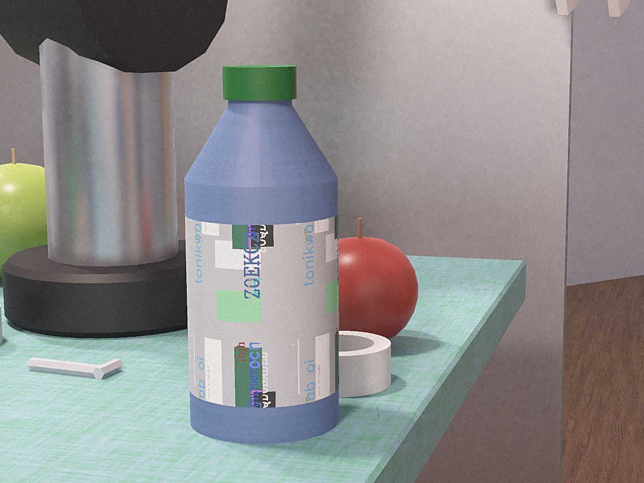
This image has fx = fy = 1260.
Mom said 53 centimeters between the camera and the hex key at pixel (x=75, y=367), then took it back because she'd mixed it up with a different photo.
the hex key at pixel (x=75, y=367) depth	60.3 centimeters
